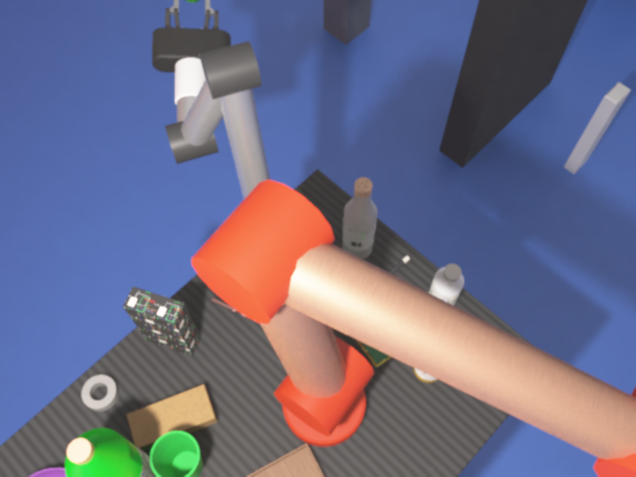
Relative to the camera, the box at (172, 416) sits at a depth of 1.164 meters.
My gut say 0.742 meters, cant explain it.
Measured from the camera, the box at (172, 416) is 1.164 meters away.
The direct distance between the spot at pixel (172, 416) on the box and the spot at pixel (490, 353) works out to 0.624 meters.
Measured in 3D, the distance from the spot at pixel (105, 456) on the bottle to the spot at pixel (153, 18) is 2.288 meters.
